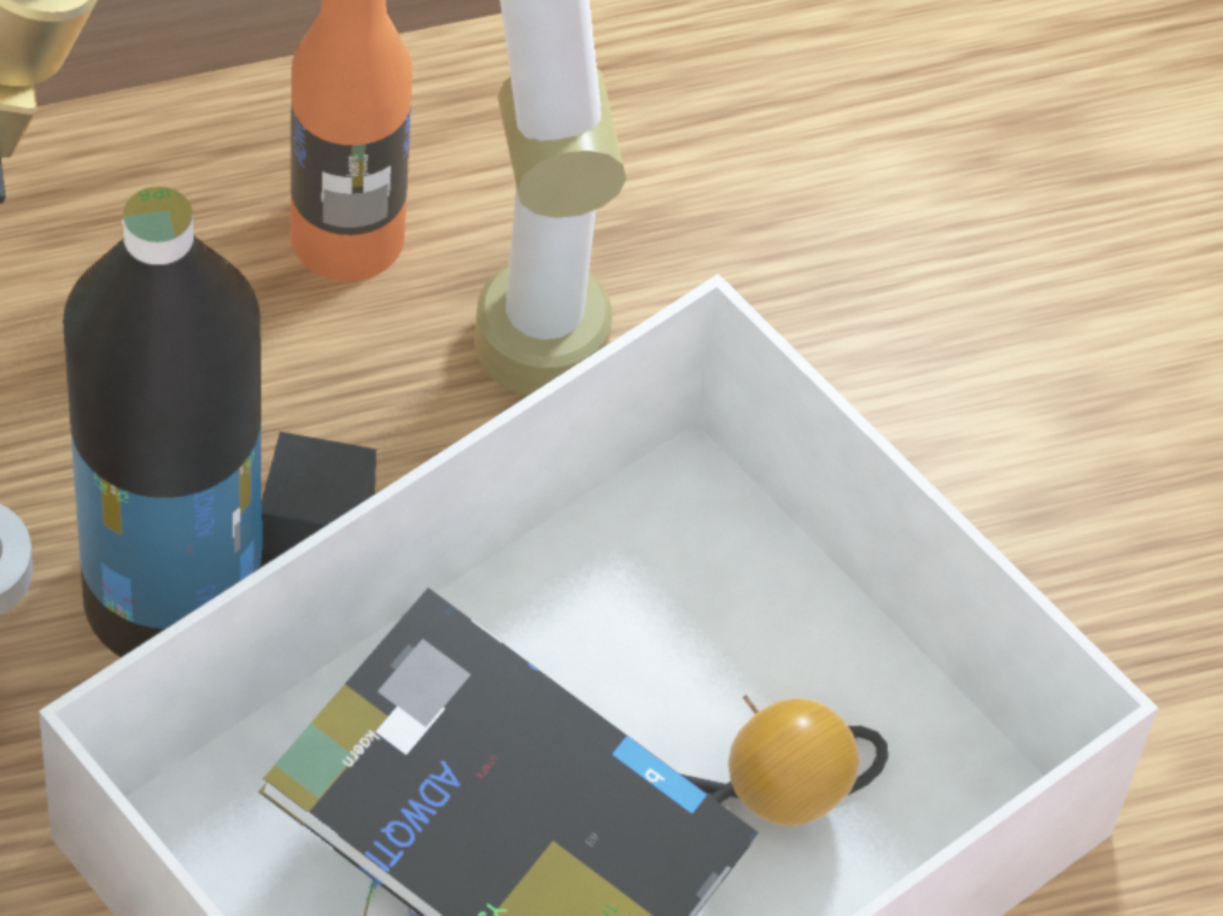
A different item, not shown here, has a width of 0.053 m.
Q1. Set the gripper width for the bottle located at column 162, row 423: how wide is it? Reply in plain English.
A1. Approximately 0.09 m.

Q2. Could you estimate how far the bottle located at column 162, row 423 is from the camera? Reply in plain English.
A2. It's 1.78 m away.

